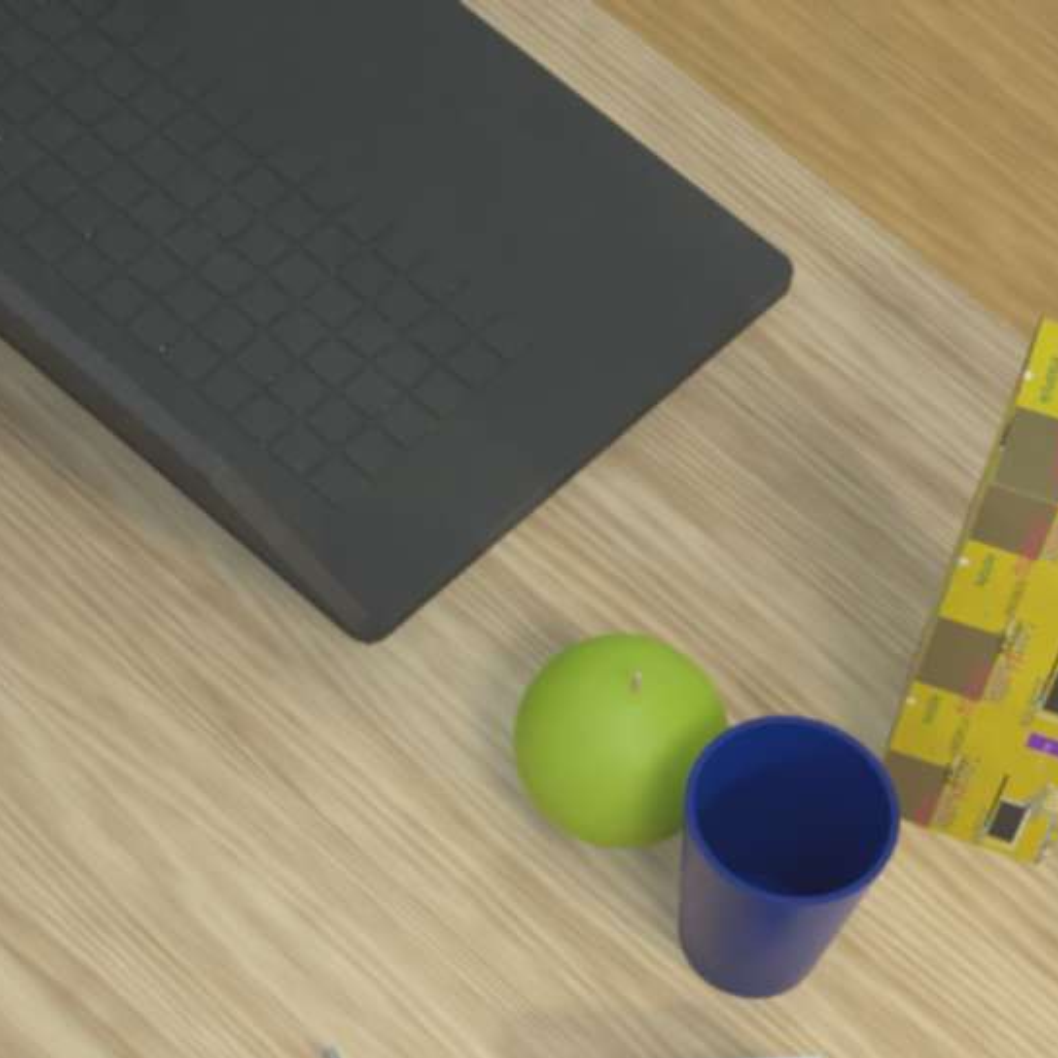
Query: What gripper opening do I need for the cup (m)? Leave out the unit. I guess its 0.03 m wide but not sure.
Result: 0.07
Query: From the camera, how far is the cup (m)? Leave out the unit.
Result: 1.36
